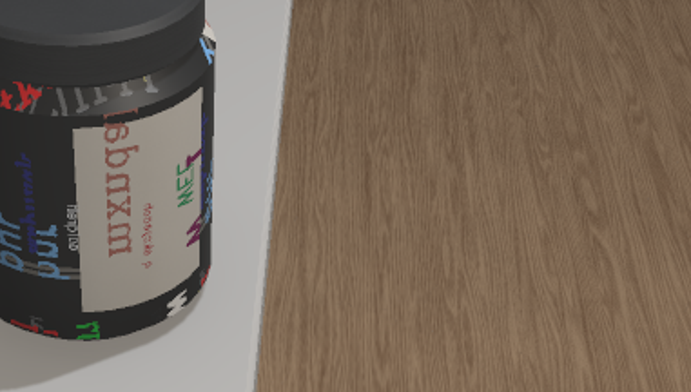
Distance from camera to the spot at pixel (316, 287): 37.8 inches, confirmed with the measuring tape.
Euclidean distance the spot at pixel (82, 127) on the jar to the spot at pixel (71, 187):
0.5 inches
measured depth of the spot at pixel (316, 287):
37.8 inches
